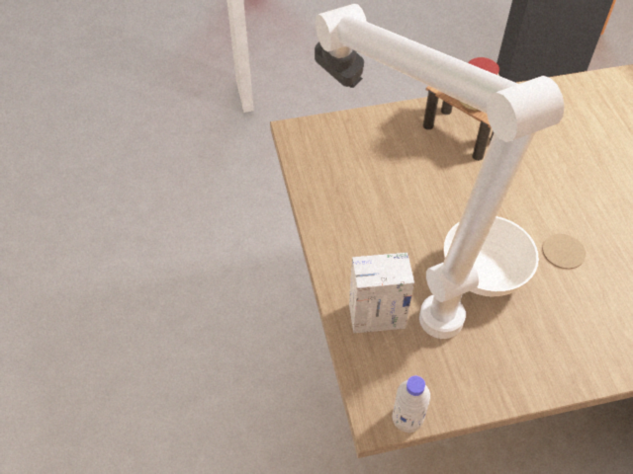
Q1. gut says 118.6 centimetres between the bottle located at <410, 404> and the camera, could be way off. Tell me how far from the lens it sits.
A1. Approx. 120.6 centimetres

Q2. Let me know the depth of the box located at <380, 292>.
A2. Approx. 129.5 centimetres

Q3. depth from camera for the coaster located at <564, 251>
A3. Approx. 151.5 centimetres

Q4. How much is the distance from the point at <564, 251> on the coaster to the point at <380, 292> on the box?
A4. Approx. 46.2 centimetres

